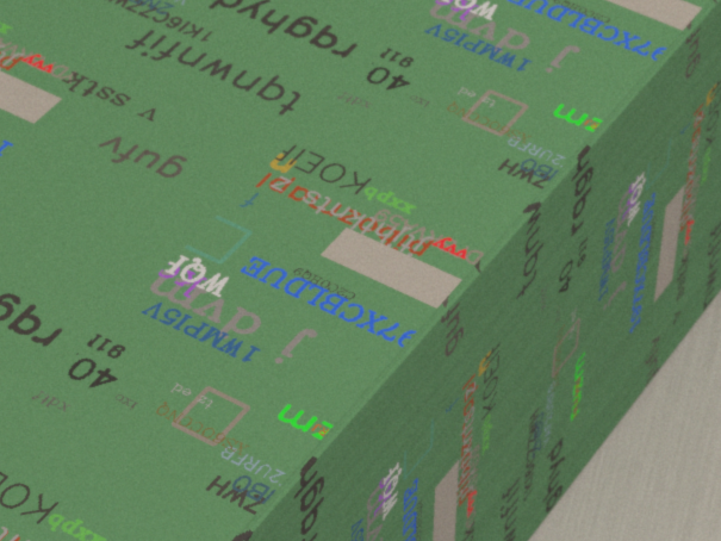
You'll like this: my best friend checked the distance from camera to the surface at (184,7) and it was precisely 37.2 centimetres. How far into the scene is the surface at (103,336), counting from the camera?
32.4 centimetres
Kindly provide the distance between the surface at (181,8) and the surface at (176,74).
1.5 centimetres
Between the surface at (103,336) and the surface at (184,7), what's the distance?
6.8 centimetres
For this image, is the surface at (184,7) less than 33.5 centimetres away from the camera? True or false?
false
